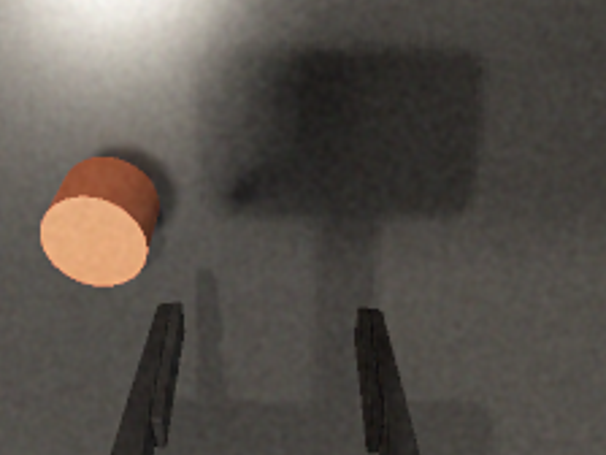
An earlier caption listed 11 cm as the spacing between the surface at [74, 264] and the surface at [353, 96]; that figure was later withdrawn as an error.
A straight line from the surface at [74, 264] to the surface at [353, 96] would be 9 cm long.
